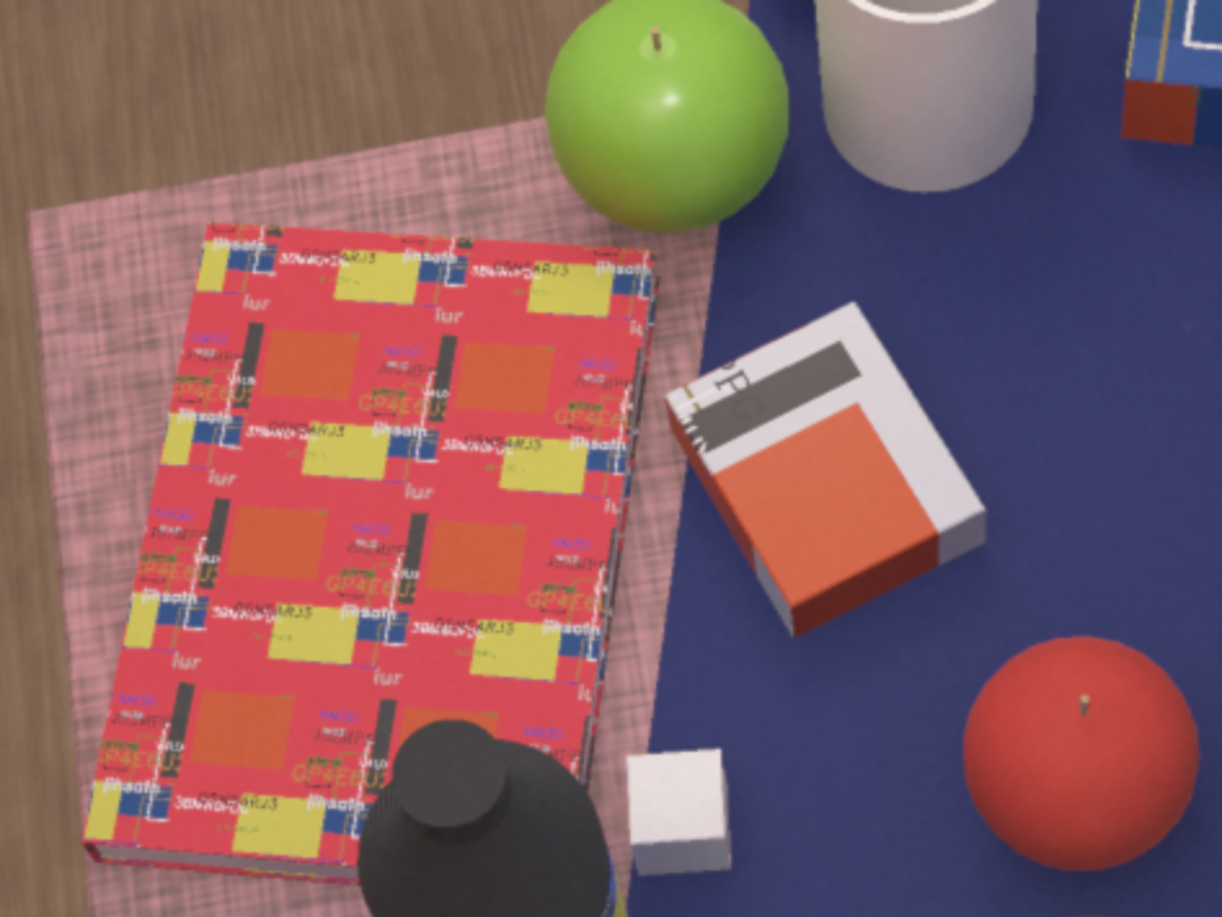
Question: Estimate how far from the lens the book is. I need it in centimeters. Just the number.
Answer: 108.6

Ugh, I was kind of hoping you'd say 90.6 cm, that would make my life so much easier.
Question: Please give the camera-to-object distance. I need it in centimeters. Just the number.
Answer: 108.6

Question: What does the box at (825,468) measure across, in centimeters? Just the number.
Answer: 7.3

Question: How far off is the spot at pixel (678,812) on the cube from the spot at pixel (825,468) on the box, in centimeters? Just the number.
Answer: 12.8

